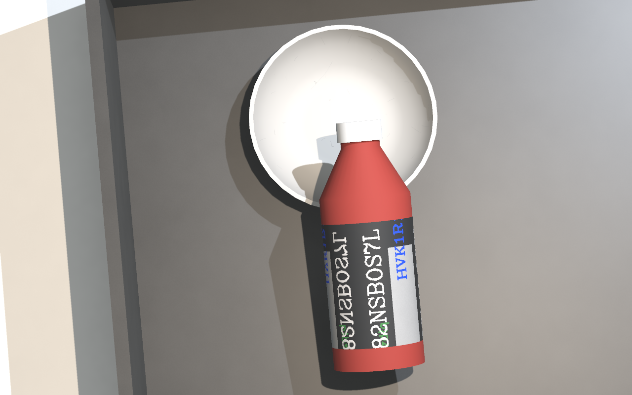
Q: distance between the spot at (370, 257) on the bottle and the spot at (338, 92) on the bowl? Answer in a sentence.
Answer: The distance from the spot at (370, 257) on the bottle to the spot at (338, 92) on the bowl is 0.15 meters.
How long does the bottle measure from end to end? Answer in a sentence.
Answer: The true length of the bottle, not its pixel size, is 0.16 meters.
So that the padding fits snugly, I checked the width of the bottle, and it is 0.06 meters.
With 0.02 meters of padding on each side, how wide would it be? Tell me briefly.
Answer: It works out to 0.1 meters.
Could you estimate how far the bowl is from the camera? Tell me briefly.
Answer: The bowl is at a depth of 1.48 meters.
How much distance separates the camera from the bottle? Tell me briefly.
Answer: The scene depth at the bottle is 1.38 meters.
